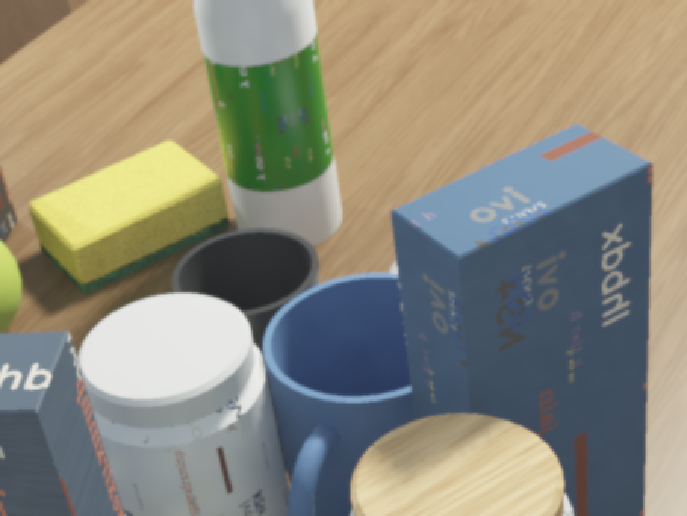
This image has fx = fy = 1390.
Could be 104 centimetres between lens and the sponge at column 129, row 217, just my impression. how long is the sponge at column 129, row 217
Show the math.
Distance: about 78.3 cm
Edges: (46, 253), (219, 177)
Size in pixels = sqrt((219 - 46)^2 + (253 - 177)^2) = 189 px
True size = distance * size in pixels / focal length = 78.3 * 189 / 1390 = 10.6 cm
